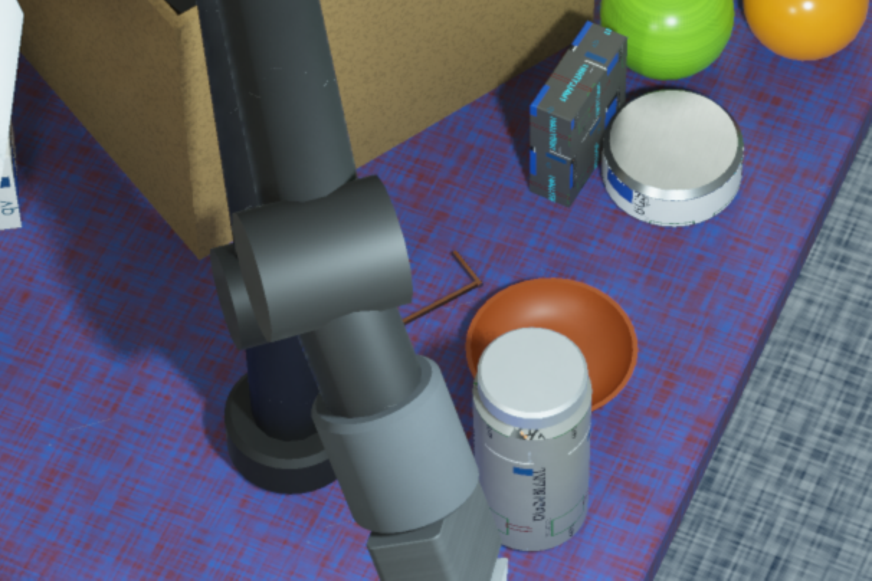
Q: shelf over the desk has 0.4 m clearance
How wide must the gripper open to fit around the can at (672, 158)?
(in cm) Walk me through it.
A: Distance: about 232.8 cm
Edges: (604, 154), (741, 162)
Size in the image = sqrt((741 - 604)^2 + (162 - 154)^2) = 137 px
Focal length: about 3860 px
Physical size = distance * size in the image / focal length = 232.8 * 137 / 3860 = 8.3 cm
